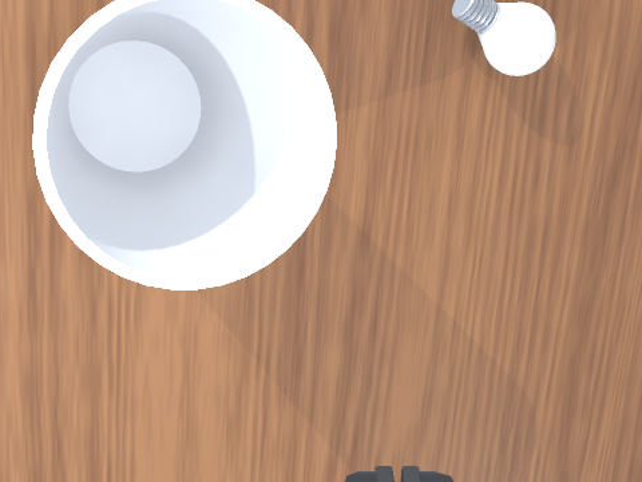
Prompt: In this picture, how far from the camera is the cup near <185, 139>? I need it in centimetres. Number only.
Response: 28.7

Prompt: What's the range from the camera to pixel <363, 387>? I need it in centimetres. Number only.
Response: 35

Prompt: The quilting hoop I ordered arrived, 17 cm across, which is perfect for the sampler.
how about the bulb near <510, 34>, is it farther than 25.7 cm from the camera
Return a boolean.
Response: true

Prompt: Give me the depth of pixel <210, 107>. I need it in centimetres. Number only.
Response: 27.7

